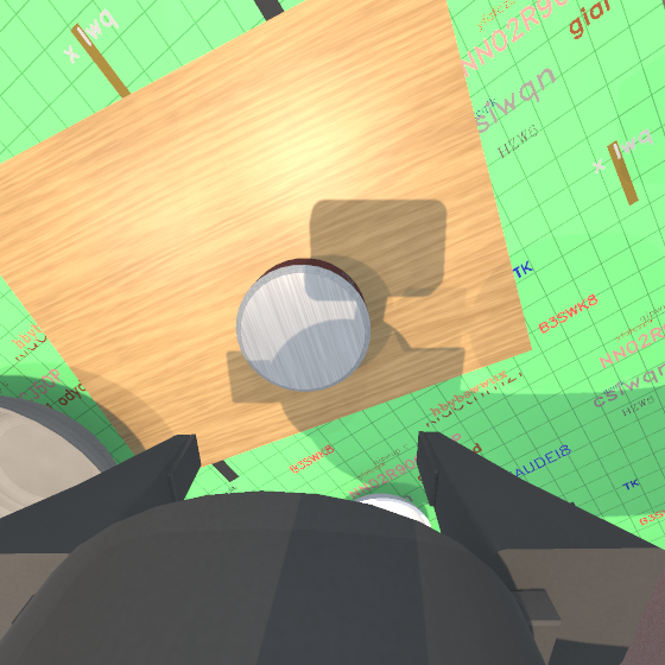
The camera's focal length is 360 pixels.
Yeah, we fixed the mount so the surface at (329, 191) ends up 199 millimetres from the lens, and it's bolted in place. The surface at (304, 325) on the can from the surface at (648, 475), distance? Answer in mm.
284

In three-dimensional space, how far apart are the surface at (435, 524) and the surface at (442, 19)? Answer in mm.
324

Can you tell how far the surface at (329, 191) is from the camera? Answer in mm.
199

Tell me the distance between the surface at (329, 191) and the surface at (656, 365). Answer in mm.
239

